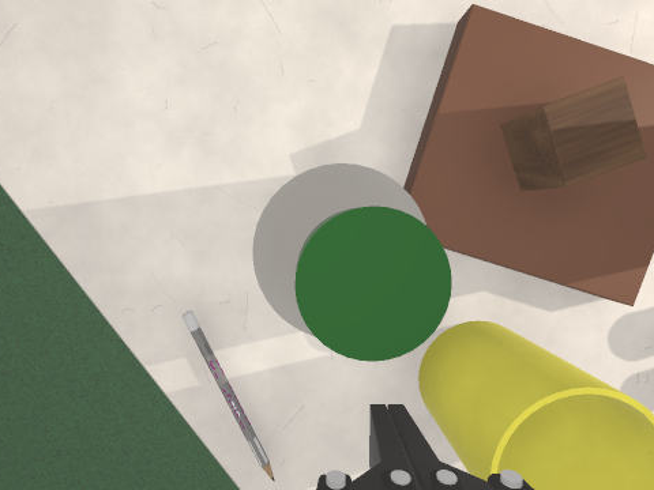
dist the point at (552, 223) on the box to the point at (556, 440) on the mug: 13.4 centimetres
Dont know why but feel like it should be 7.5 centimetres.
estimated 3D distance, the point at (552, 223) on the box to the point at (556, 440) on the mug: 13.4 centimetres
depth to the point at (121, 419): 120 centimetres
